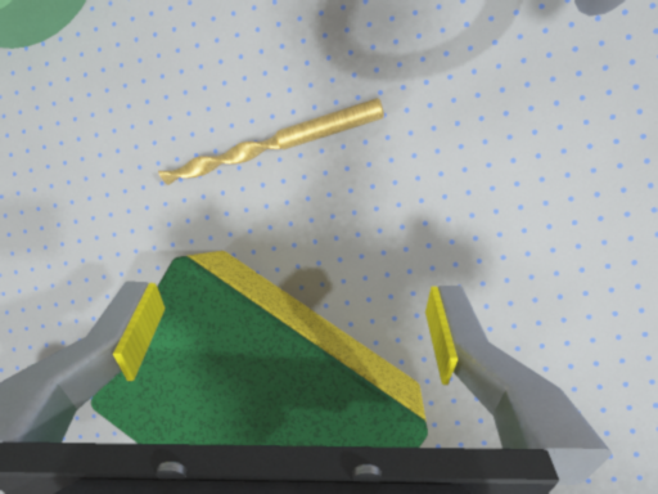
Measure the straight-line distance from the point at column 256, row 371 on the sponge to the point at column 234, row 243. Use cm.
6.1 cm.
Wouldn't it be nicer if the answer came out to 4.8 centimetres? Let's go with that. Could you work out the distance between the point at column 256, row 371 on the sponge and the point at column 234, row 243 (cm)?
6.1 cm.
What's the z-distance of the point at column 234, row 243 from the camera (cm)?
17.5 cm.
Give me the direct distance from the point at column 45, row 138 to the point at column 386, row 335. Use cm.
17.9 cm.
